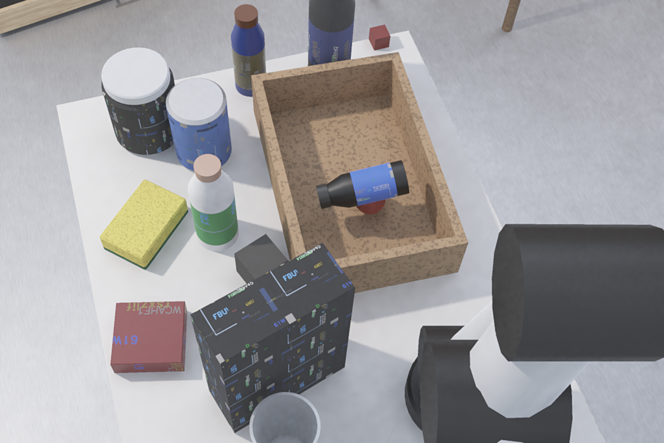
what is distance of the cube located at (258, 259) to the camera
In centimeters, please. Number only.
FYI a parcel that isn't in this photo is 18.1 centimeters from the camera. 102
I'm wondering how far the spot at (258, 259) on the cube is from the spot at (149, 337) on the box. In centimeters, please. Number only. 15.4
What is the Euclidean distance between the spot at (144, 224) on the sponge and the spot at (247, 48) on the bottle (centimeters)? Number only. 26.5
